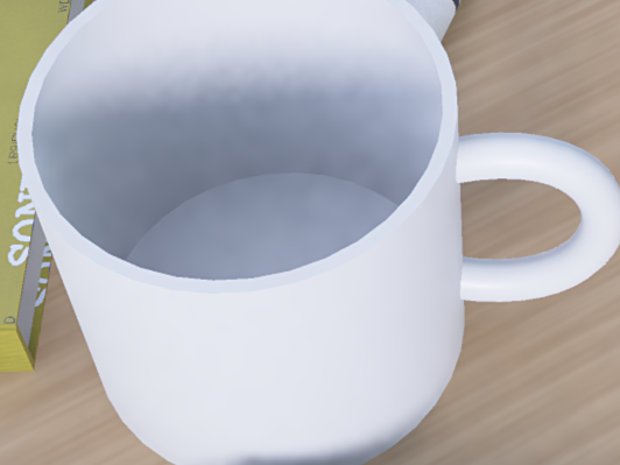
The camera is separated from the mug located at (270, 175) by 43.9 centimeters.
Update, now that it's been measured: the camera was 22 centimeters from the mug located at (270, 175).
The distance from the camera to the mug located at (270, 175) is 22 centimeters.
